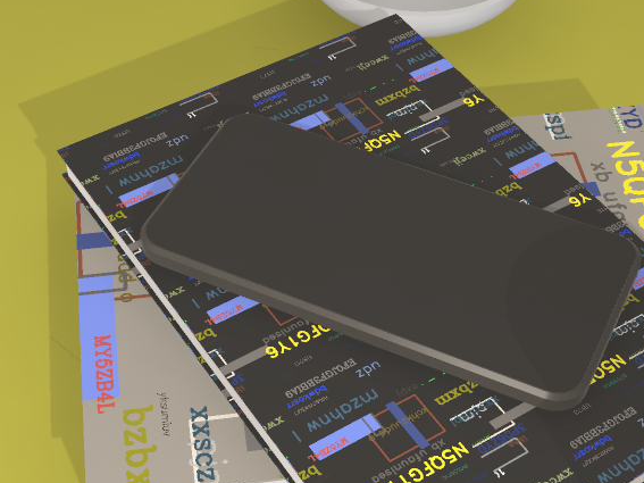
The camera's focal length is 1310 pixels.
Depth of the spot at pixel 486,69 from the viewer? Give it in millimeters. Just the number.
542

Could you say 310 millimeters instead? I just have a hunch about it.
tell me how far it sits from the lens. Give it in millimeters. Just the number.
542

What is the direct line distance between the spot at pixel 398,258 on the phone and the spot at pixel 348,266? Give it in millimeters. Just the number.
16

